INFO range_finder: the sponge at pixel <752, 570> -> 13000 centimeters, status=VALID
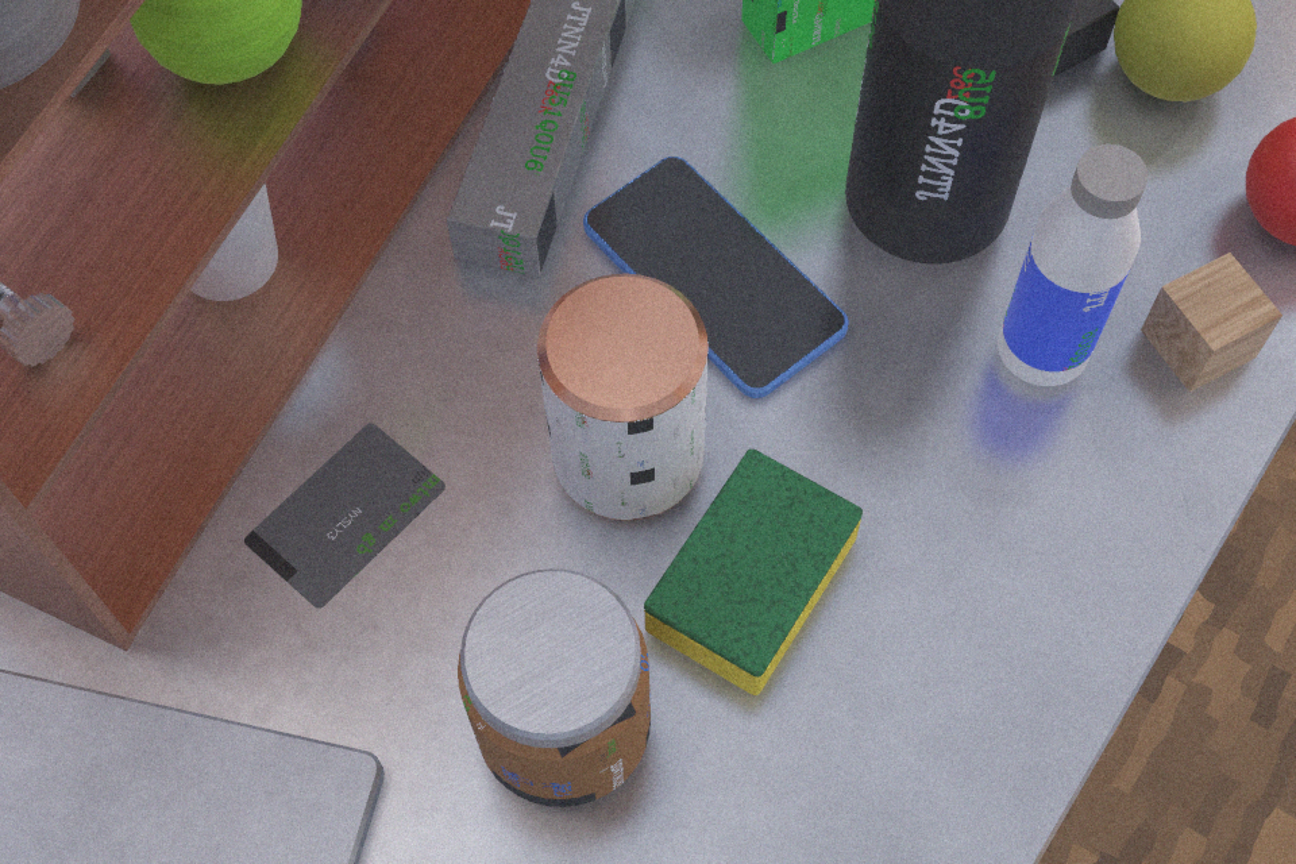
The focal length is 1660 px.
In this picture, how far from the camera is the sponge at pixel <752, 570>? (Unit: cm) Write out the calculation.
13000 centimeters can't be right, so I'll go by the picture.
Physical span ≈ 9.9 cm
Edge pixels: (695, 659), (808, 478)
Span in the image = √((808 − 695)² + (659 − 478)²) = 213 px
Distance = focal length × physical span / span in the image = 1660 × 9.9 / 213 = 77.2 cm
